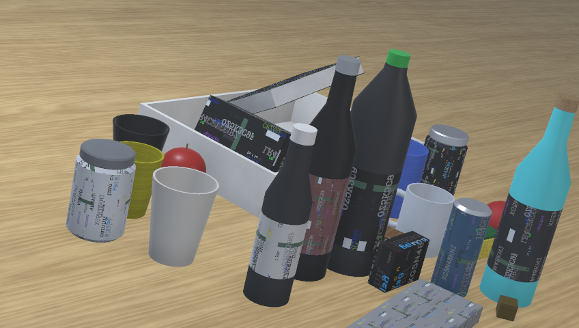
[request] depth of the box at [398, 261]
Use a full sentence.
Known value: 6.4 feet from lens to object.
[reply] The z-distance from the camera to the box at [398, 261] is 6.4 feet.
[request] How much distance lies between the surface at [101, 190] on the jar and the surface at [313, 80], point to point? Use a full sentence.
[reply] The 3D distance between the surface at [101, 190] on the jar and the surface at [313, 80] comes to 2.3 feet.
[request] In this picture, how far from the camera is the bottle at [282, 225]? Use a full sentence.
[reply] The camera is separated from the bottle at [282, 225] by 5.8 feet.
